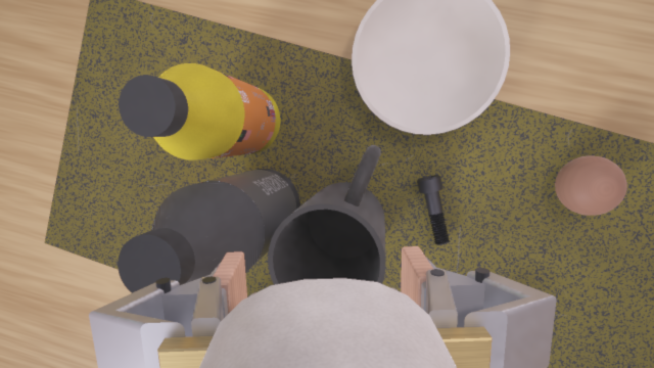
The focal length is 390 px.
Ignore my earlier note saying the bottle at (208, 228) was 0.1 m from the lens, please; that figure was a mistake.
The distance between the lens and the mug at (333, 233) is 0.33 m.
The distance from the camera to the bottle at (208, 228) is 0.2 m.
